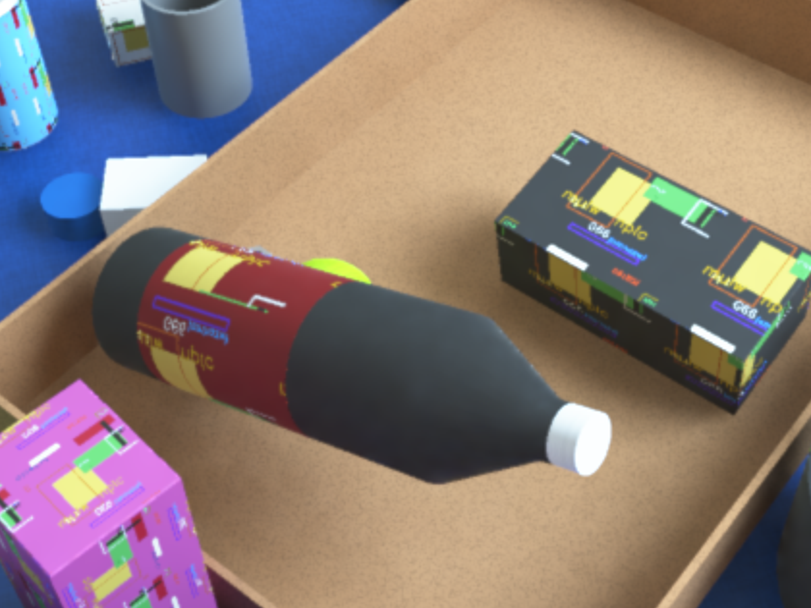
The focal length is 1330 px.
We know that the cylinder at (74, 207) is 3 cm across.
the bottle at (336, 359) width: 7 cm
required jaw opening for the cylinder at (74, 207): 3 cm
